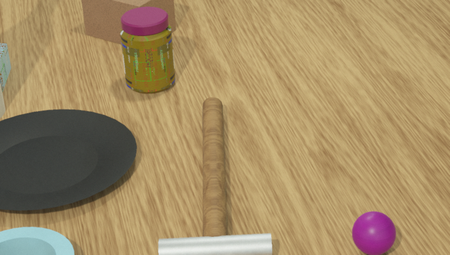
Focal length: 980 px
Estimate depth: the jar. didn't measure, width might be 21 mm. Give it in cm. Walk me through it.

Physical size ~ 6.3 cm
Endpoints: (122, 53), (172, 47)
Apparent size = sqrt((172 - 122)**2 + (53 - 47)**2) = 50 px
Depth = focal length * physical size / apparent size = 980 * 6.3 / 50 = 123.5 cm
